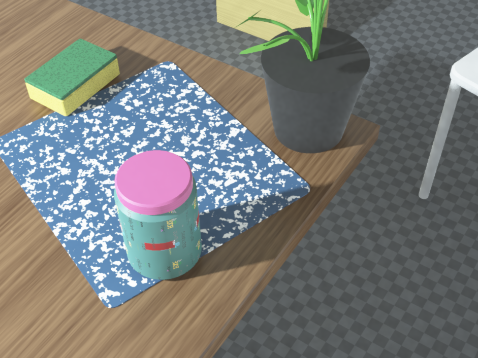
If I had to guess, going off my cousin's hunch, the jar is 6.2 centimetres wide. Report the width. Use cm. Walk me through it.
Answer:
Depth ≈ 66.3 cm
Edges: (119, 218), (198, 211)
Span in the image = √((198 − 119)² + (218 − 211)²) = 79 px
Focal length ≈ 670 px
Physical span = depth × span in the image ÷ focal length = 66.3 × 79 ÷ 670 = 7.8 cm
